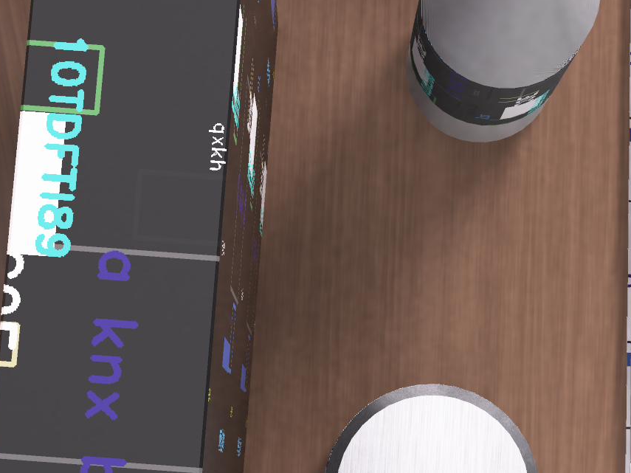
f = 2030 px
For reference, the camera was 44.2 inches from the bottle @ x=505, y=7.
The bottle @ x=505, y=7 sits 44.2 inches from the camera.
